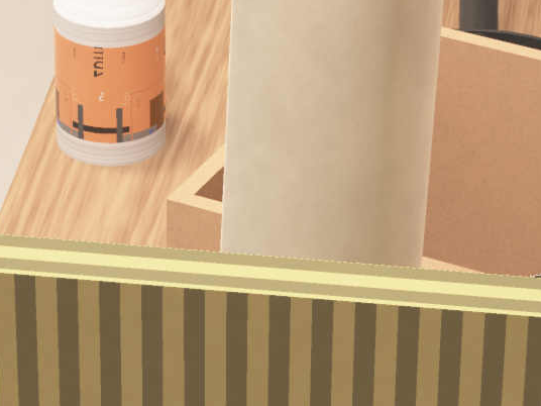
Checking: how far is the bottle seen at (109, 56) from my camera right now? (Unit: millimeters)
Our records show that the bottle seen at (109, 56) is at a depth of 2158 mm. 2158
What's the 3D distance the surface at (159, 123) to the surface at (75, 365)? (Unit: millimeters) 1130
